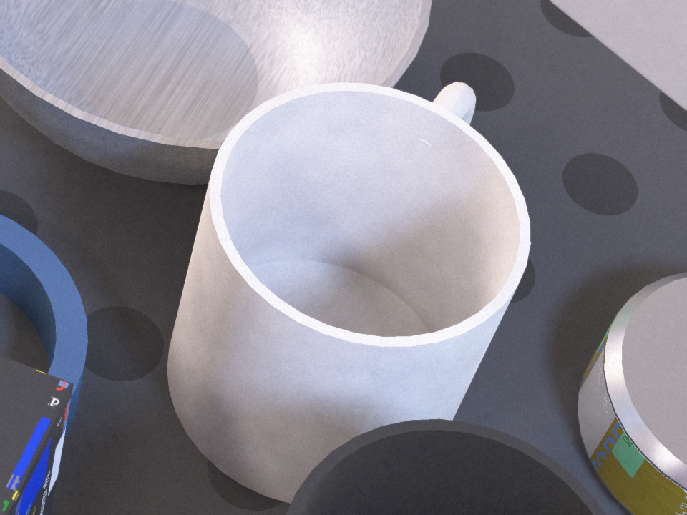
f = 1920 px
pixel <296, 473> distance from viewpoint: 0.544 metres.
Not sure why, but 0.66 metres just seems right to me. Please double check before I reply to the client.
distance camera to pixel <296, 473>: 0.544 metres.
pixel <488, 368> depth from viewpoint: 0.6 metres.
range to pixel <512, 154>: 0.653 metres.
